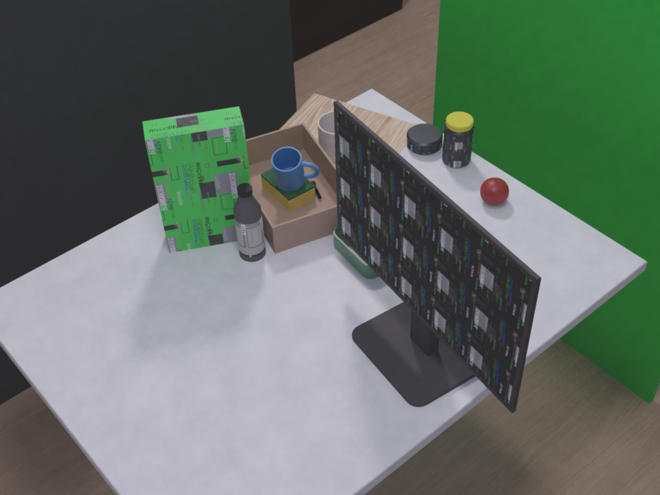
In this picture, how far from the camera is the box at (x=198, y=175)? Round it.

182 cm

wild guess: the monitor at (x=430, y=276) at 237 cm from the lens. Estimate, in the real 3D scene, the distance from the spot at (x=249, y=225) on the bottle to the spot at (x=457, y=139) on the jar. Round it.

53 cm

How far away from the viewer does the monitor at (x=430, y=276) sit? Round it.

155 cm

